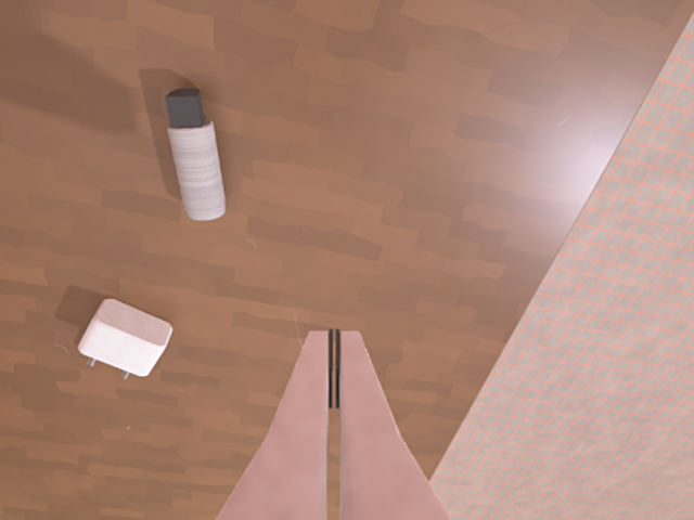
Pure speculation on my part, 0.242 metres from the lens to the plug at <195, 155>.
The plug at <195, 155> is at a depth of 0.201 metres.
